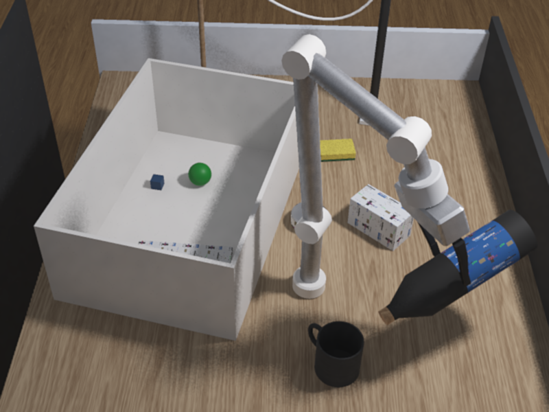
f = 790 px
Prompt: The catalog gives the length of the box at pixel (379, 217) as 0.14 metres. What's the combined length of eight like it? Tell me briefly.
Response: Going by the figure you gave, it's 1.12 metres.

